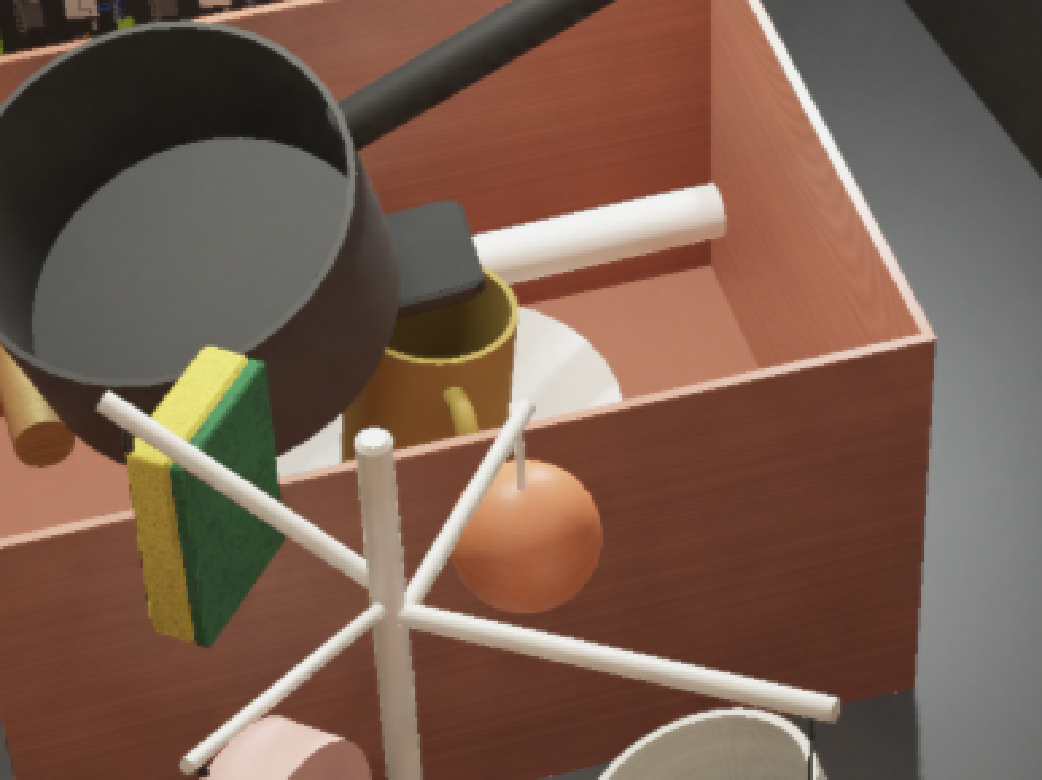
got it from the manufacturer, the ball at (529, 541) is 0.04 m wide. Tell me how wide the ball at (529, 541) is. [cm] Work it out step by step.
Real size = 4.0 cm (your figure)
There's nothing to calculate: the width is 4.0 cm.
